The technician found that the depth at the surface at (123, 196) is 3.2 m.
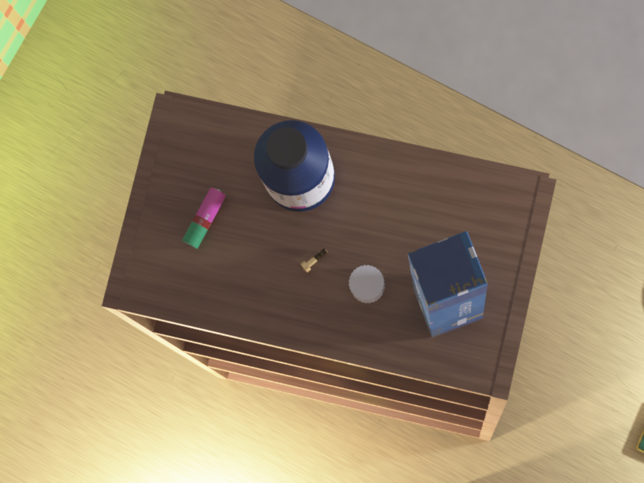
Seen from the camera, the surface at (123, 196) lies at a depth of 3.2 m.
